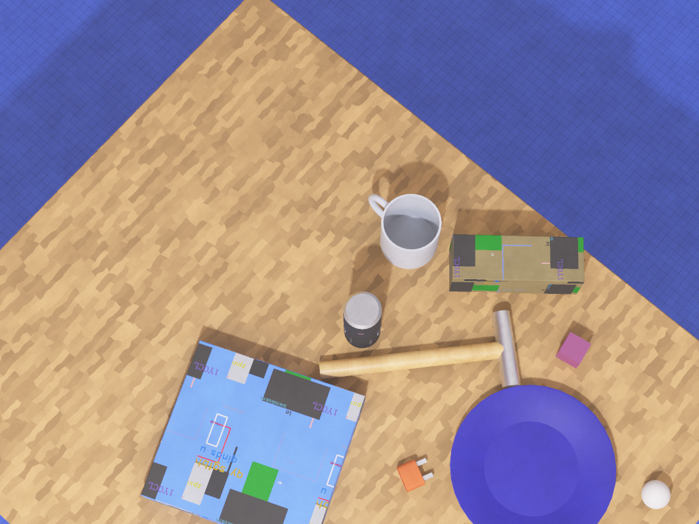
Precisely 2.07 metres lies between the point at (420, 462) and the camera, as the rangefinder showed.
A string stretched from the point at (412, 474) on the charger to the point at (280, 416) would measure 0.23 metres.
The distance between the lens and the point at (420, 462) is 2.07 metres.
